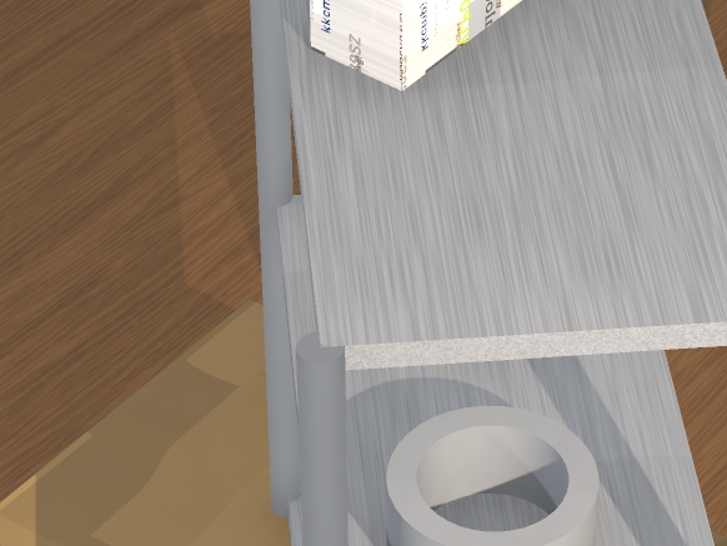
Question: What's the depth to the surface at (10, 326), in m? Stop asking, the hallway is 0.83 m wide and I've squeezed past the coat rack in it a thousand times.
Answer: Roughly 2.89 m.

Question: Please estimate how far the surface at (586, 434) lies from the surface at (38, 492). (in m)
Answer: Roughly 0.47 m.

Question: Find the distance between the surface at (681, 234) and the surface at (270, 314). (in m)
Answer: Roughly 0.5 m.

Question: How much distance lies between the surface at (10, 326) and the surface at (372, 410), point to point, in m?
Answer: Roughly 1.47 m.

